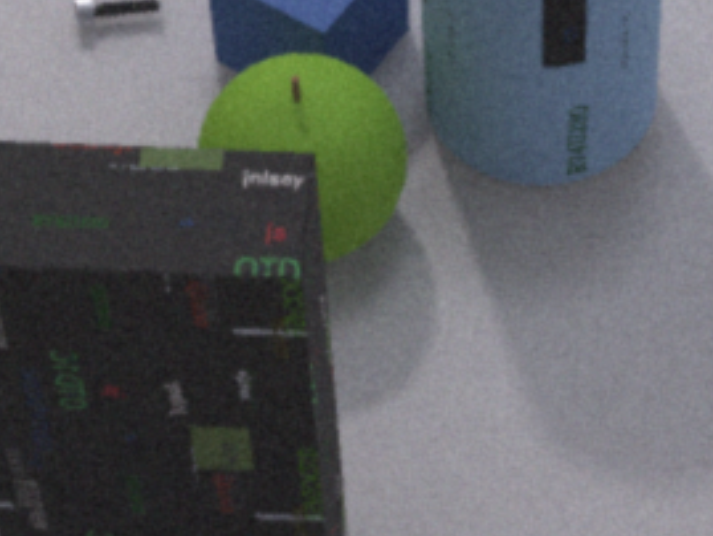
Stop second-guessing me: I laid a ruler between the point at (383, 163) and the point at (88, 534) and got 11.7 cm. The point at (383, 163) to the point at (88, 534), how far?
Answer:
11.7 cm
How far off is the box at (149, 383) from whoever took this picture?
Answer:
around 68.3 cm
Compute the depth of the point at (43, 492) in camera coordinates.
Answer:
around 72 cm
